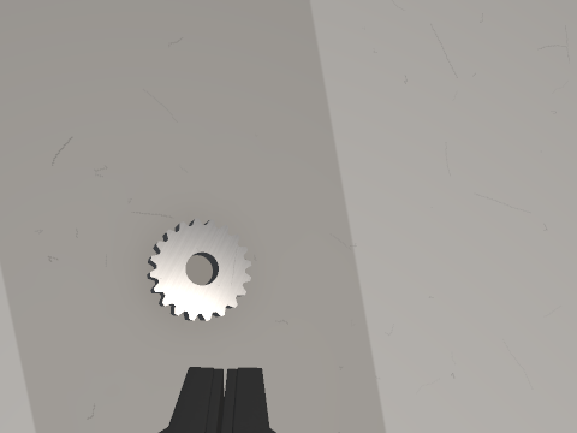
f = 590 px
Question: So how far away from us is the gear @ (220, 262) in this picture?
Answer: 19.3 centimetres.

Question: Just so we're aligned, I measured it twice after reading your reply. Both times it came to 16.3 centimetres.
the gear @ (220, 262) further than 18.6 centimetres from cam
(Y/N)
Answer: N.

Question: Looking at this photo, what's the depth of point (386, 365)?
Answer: 18.3 centimetres.

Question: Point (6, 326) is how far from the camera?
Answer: 15.1 centimetres.

